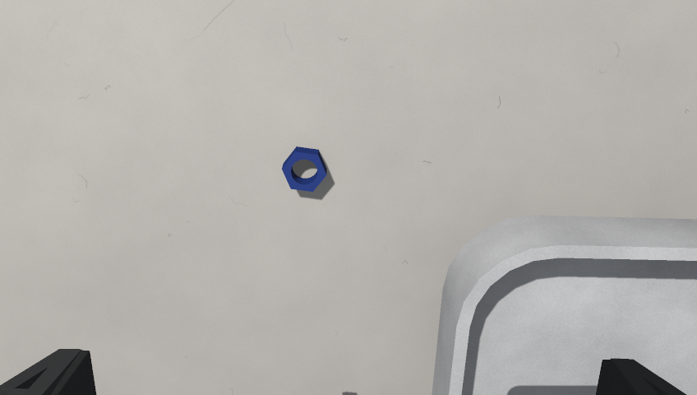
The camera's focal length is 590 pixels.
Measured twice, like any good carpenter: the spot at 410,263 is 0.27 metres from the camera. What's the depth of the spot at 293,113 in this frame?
0.245 metres
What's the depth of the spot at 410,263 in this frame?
0.27 metres
